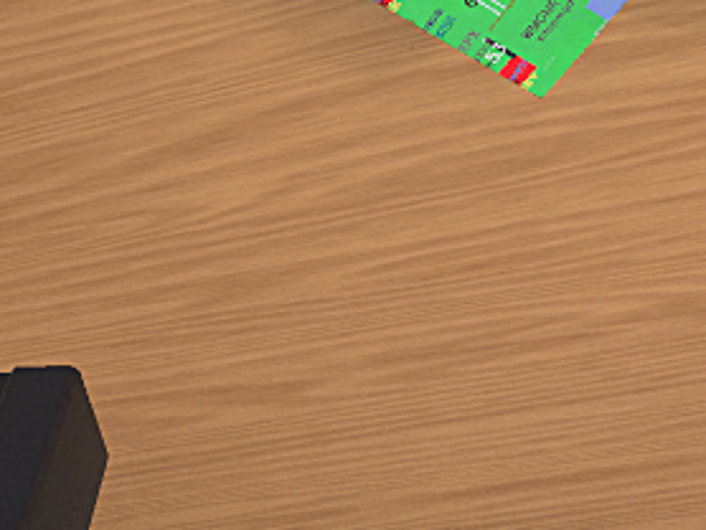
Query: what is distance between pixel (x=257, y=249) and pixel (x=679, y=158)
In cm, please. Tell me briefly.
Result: ~20.1cm
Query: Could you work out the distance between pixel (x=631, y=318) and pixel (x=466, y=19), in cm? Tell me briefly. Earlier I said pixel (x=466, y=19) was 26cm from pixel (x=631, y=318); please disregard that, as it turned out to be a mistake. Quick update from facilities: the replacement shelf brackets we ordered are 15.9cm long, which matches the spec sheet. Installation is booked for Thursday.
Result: About 24.7cm apart.
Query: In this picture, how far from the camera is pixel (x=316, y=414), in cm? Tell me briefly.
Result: 57.1cm, roughly.
